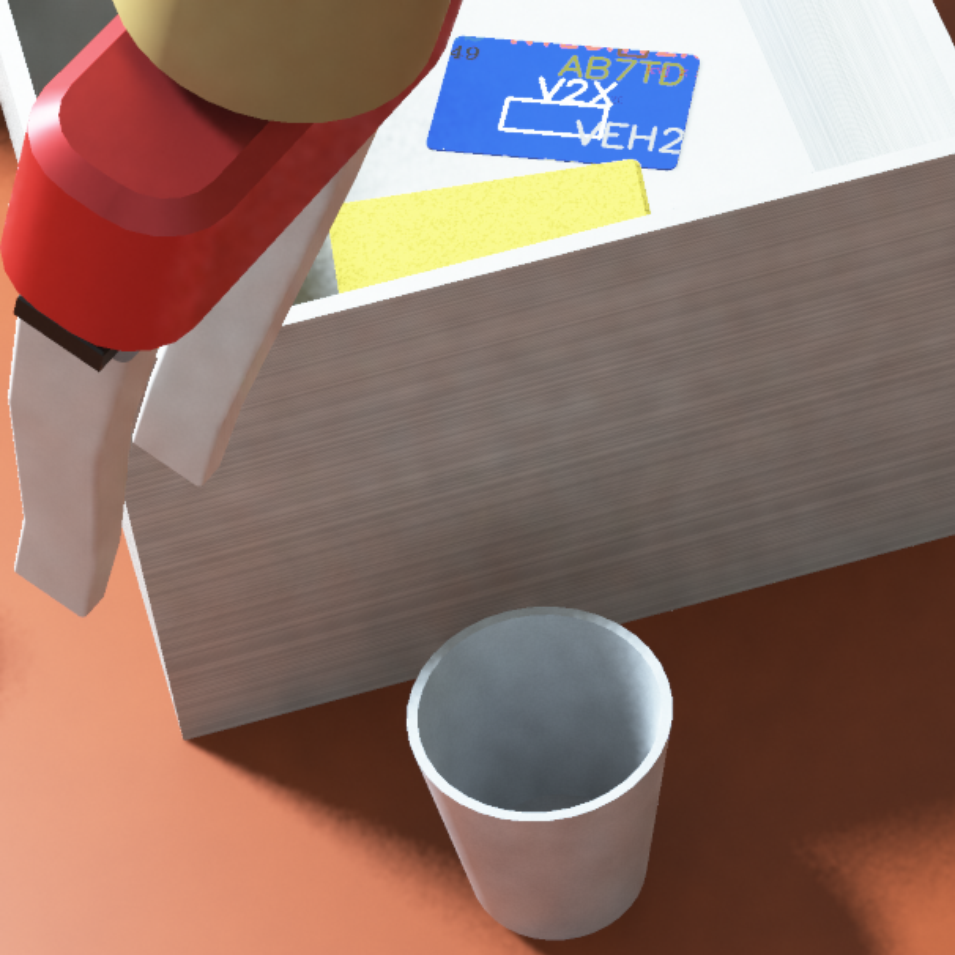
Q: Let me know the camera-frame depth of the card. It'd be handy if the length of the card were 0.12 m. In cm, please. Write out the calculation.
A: Actual size ≈ 8.6 cm
Edges: (440, 92), (688, 113)
Size in pixels = sqrt((688 - 440)^2 + (113 - 92)^2) = 249 px
Focal length ≈ 4130 px
Depth = focal length * actual size / size in pixels = 4130 * 8.6 / 249 = 142.6 cm
